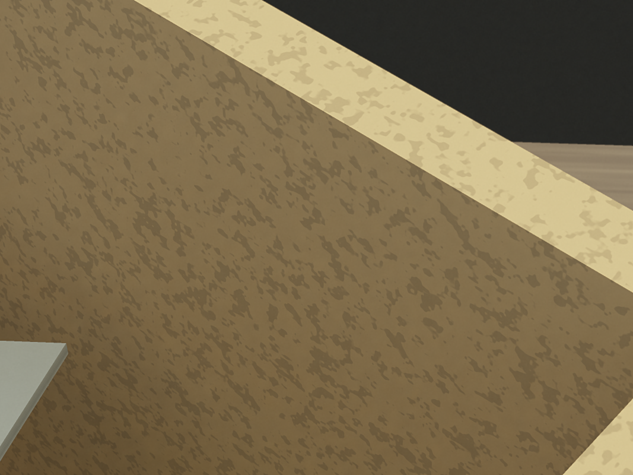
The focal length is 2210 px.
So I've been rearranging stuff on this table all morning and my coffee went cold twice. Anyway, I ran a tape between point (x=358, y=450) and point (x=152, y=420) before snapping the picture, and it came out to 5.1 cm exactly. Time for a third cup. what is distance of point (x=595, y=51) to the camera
89.5 cm

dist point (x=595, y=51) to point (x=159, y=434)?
55.9 cm

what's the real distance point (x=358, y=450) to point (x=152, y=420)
5.1 cm

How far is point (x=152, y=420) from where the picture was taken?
36.4 cm

